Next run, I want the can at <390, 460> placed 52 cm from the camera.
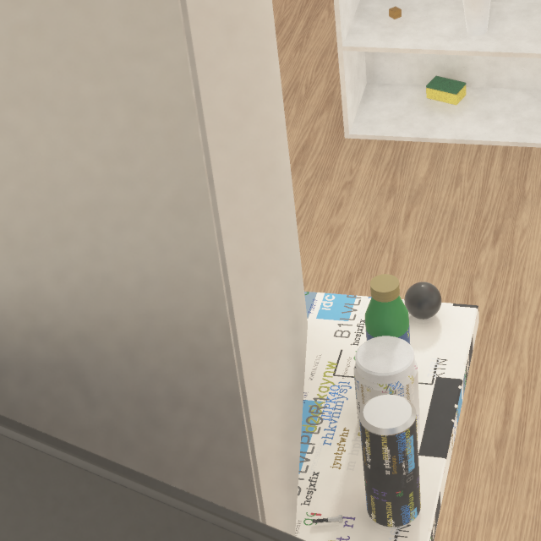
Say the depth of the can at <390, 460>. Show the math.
Real size ≈ 5.1 cm
Opposite edges: (362, 462), (417, 459)
Size in the image = √((417 − 362)² + (462 − 459)²) = 55 px
Focal length ≈ 1370 px
Depth = focal length × real size ÷ size in the image = 1370 × 5.1 ÷ 55 = 127.0 cm
